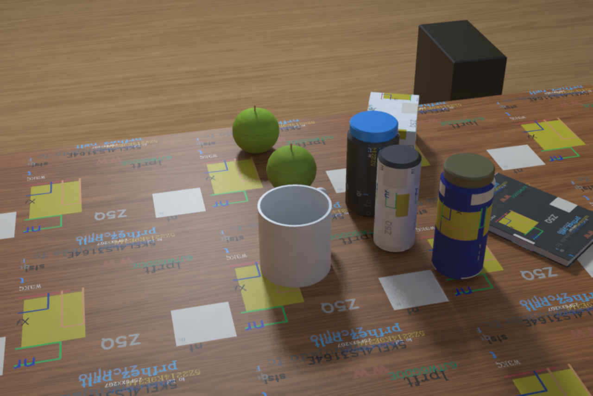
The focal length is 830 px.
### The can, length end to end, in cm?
14 centimetres

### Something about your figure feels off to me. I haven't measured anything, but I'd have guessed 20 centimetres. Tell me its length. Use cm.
14 centimetres

